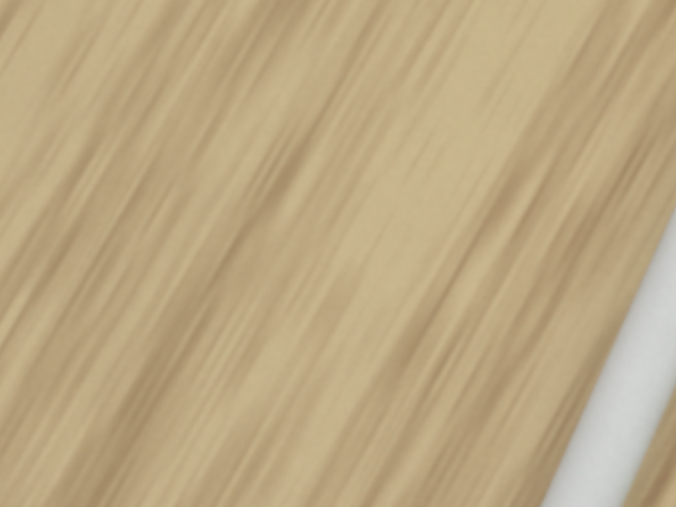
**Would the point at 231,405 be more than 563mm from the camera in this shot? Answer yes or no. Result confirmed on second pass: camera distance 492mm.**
No

